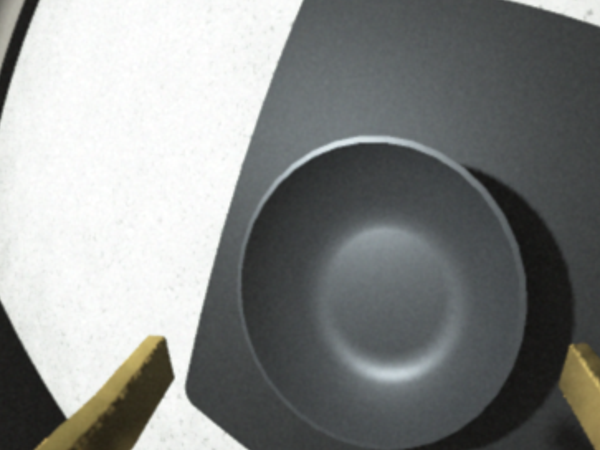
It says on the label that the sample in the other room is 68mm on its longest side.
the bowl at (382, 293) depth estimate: 241mm
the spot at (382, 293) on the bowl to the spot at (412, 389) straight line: 57mm
